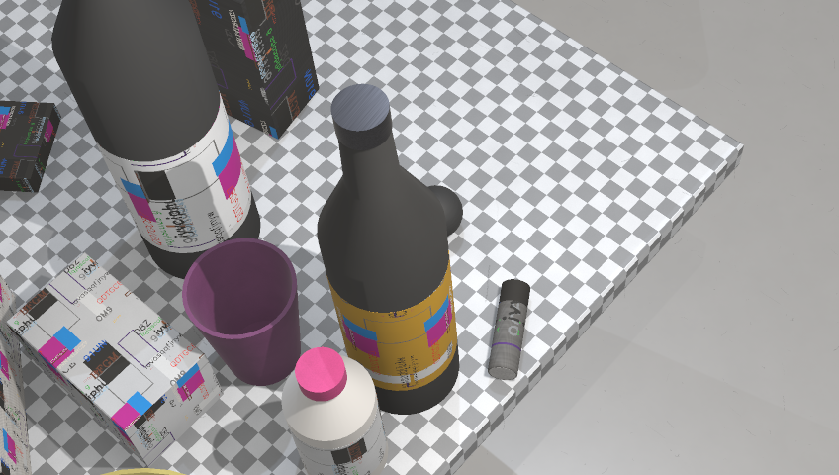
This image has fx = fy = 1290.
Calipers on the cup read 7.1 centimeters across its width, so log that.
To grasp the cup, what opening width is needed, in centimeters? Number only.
7.1
